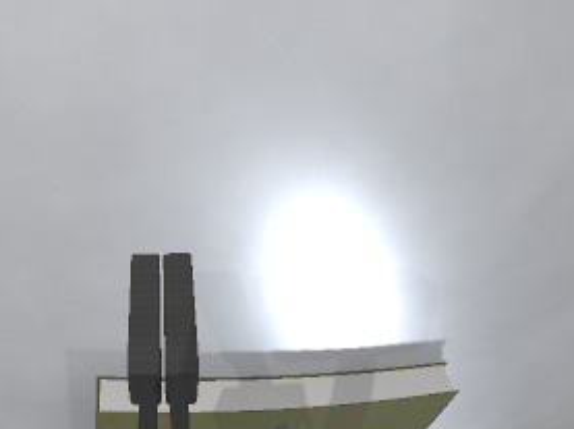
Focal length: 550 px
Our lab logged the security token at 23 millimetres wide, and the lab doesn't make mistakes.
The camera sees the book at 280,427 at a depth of 267 millimetres.
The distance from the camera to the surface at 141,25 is 141 millimetres.
